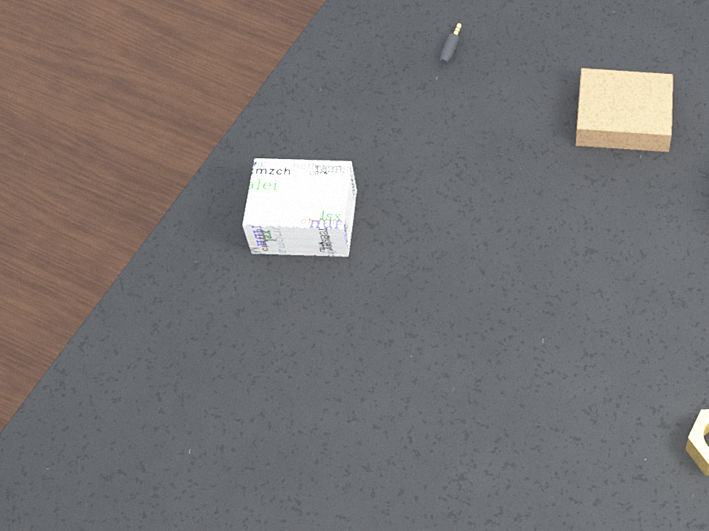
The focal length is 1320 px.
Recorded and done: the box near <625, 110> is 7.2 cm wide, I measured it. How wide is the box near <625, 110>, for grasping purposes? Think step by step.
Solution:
Physical span: about 7.2 cm (given)
Answer: 7.2 cm
